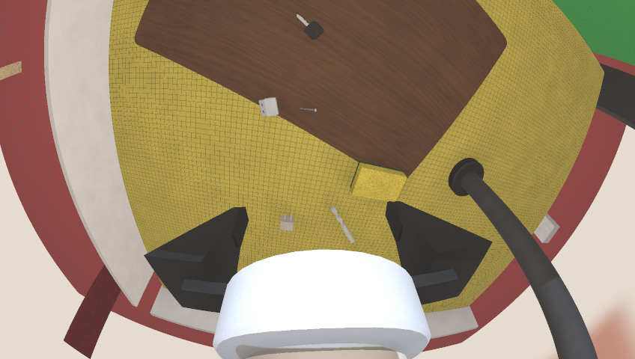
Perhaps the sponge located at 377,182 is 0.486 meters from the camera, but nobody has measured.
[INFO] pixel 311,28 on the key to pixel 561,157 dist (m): 0.788
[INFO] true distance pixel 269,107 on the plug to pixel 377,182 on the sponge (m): 0.234
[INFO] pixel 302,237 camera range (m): 0.53
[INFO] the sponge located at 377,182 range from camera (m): 0.423
